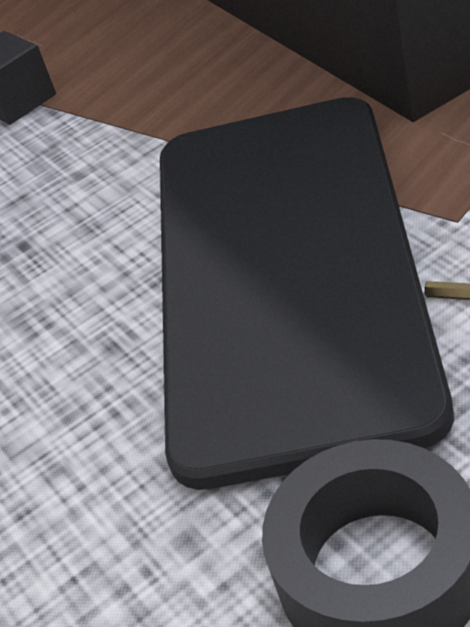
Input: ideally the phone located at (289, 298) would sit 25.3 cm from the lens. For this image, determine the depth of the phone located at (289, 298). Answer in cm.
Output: Its depth is about 33.9 cm.
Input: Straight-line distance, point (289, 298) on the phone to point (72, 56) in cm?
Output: About 20.7 cm apart.
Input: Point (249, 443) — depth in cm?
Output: It's roughly 30.2 cm from the lens.
